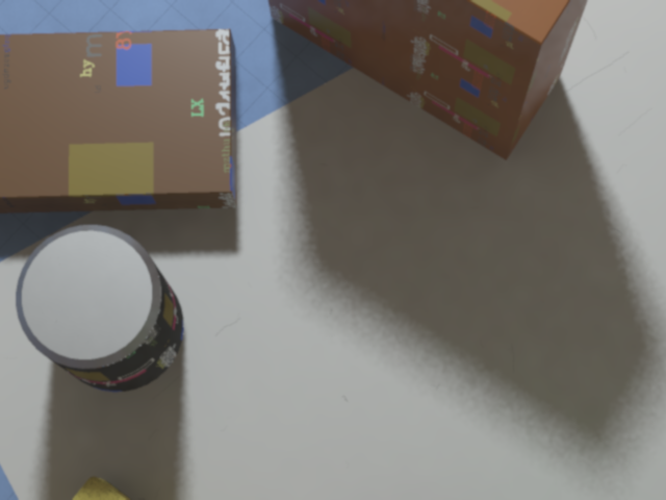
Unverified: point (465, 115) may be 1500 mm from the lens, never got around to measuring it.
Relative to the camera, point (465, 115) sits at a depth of 922 mm.
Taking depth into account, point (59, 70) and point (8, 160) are 59 mm apart.
